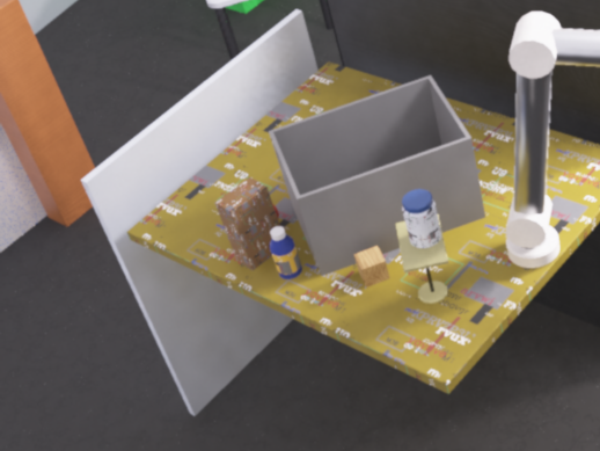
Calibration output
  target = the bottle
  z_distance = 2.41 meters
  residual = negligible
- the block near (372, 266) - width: 0.06 meters.
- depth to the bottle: 2.41 meters.
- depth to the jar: 2.18 meters.
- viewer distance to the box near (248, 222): 2.43 meters.
